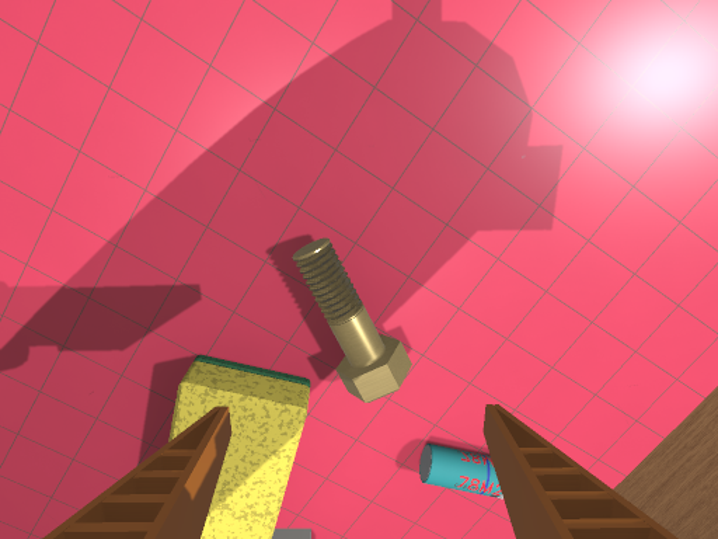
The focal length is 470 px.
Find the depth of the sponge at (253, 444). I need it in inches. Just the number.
9.1
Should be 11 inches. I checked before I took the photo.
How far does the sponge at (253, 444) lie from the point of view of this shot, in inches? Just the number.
11
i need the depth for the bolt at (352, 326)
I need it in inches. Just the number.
10.4
